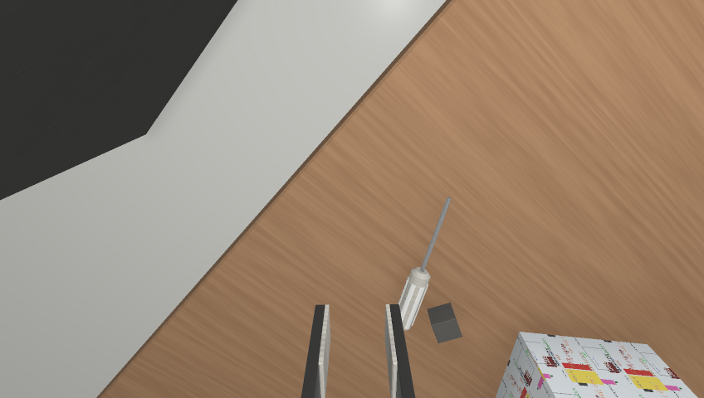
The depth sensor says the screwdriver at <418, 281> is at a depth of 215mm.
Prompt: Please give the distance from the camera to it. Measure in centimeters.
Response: 21.5

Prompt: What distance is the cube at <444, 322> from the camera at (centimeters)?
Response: 22.2

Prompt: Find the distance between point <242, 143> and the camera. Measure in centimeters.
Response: 87.6

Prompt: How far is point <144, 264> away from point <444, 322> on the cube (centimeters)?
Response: 99.9

